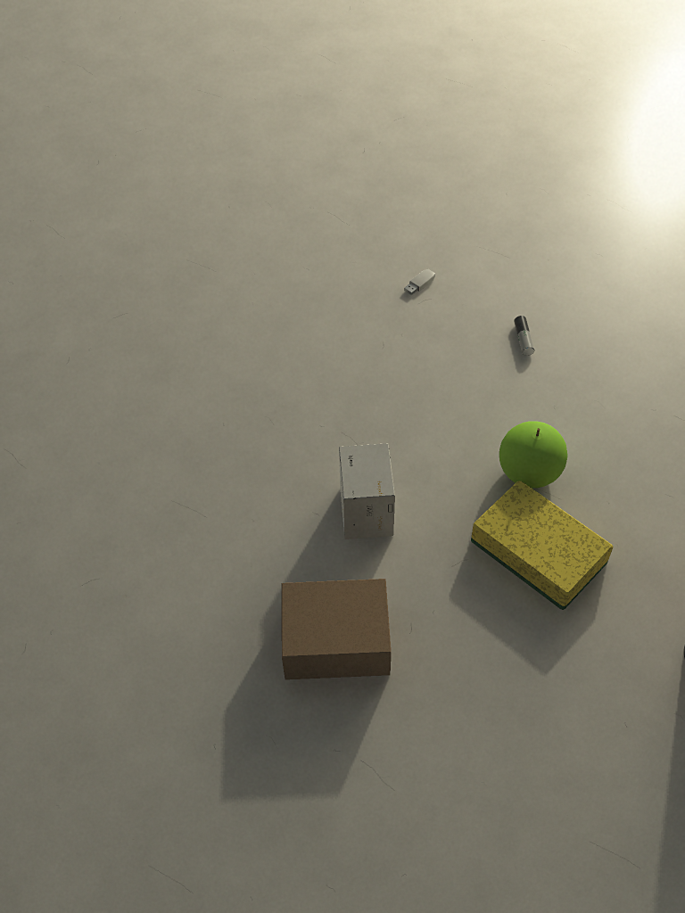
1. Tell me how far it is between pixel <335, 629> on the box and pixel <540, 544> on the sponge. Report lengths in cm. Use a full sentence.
As the crow flies, pixel <335, 629> on the box to pixel <540, 544> on the sponge is 21.7 cm.
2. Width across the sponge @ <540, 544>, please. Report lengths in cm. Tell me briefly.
Measured across, the sponge @ <540, 544> comes to 7.9 cm.
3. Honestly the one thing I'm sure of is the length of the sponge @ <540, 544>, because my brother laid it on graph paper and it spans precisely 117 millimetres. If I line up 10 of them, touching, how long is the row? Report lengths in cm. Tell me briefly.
It works out to 117 cm.
